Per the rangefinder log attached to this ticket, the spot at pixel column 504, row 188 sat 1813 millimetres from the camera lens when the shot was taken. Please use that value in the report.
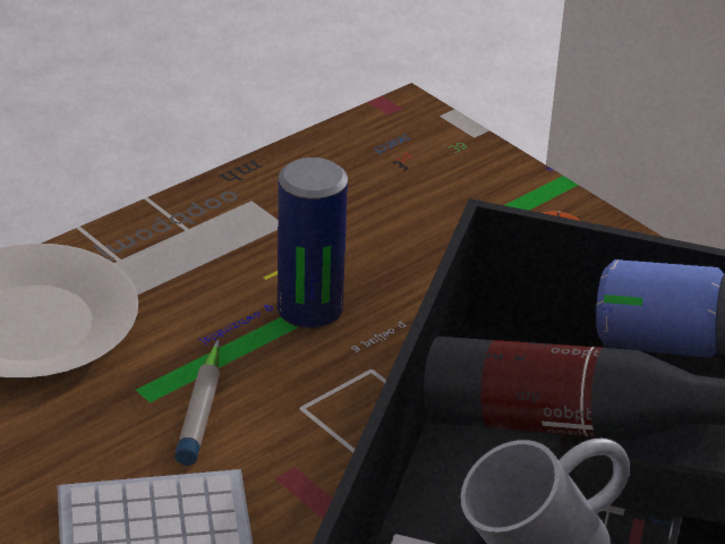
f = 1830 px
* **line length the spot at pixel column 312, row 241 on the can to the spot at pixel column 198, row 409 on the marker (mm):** 175
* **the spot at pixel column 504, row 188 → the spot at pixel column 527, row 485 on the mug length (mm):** 578
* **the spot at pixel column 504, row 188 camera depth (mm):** 1813
